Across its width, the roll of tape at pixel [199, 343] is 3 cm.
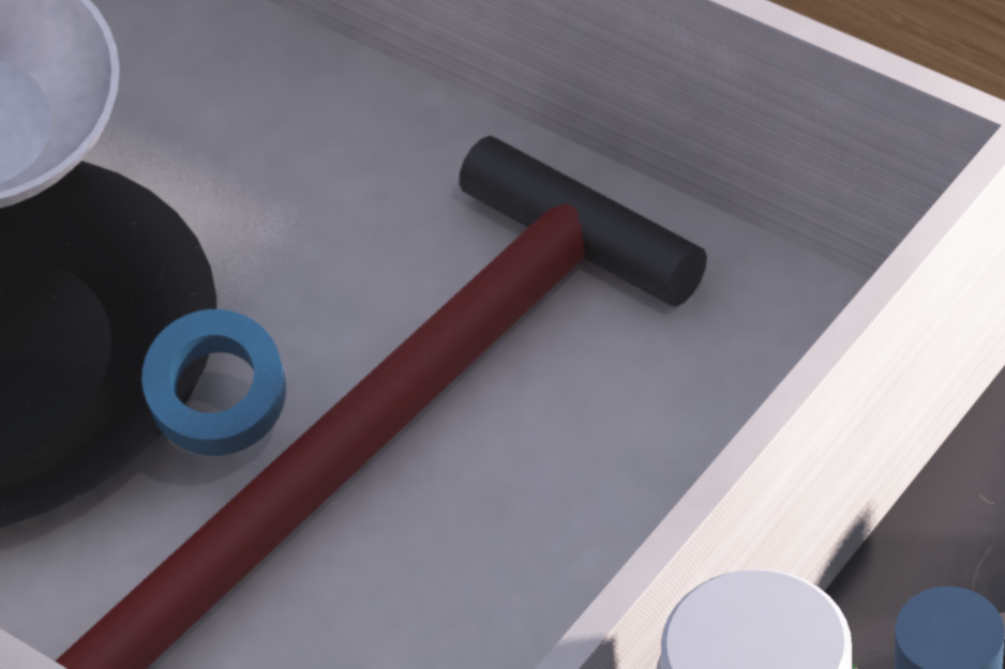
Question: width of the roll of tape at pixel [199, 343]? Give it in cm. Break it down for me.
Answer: Real size ≈ 3.0 cm (as stated)
No estimate is needed, so the answer is 3.0 cm.
